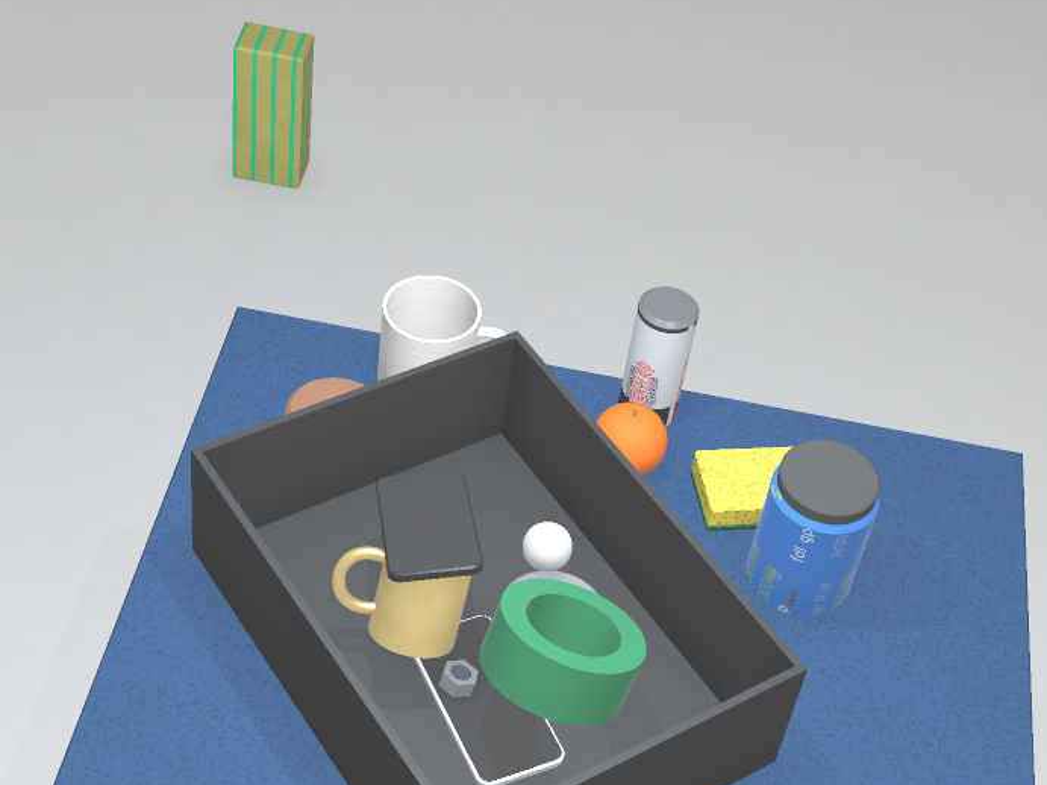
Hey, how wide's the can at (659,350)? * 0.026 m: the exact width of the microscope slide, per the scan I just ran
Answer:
0.05 m.
